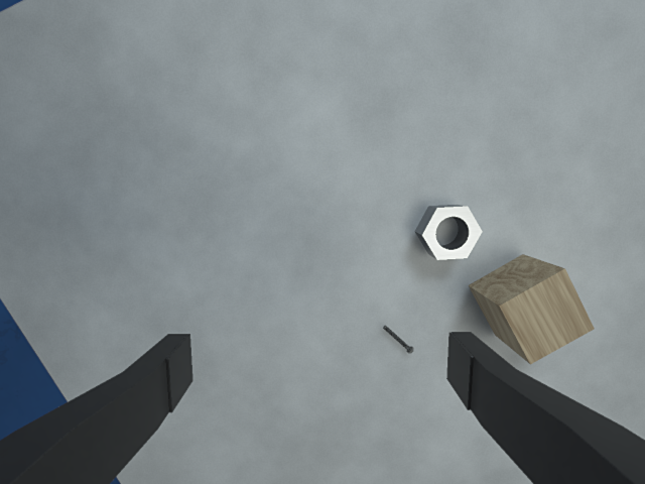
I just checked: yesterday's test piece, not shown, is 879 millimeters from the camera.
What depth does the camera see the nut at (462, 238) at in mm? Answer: 236
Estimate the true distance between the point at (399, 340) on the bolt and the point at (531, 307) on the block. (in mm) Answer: 83
